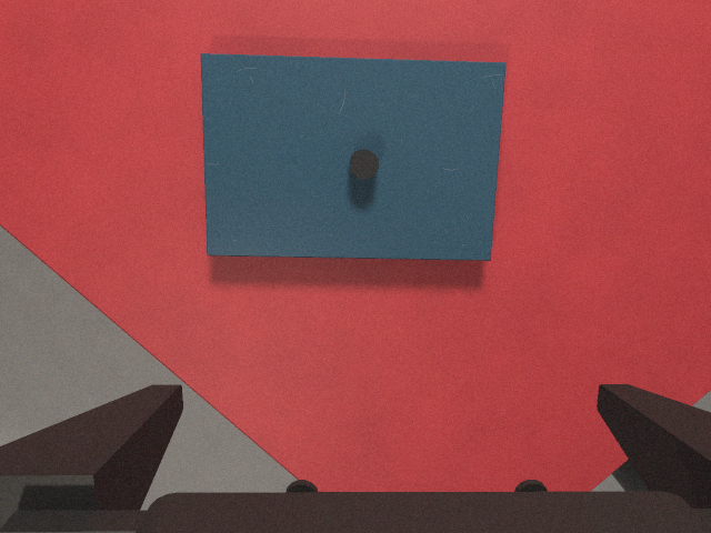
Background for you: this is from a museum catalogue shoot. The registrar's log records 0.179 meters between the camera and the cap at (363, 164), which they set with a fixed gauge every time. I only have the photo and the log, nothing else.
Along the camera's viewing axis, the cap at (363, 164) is 0.179 meters out.
